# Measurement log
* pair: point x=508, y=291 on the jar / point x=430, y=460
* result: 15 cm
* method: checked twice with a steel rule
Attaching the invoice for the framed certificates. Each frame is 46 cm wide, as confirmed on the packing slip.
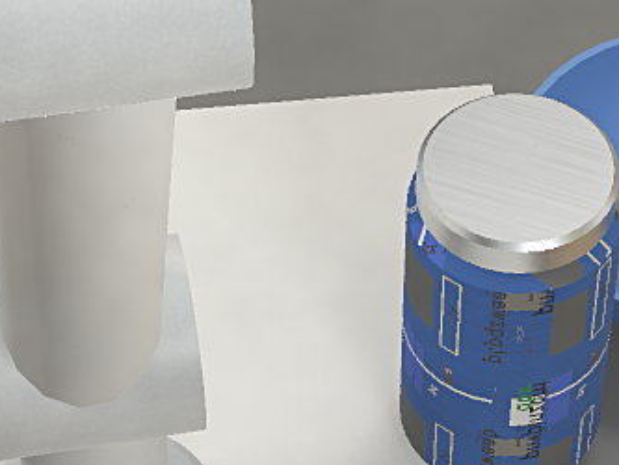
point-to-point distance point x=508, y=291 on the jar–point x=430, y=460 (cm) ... 15
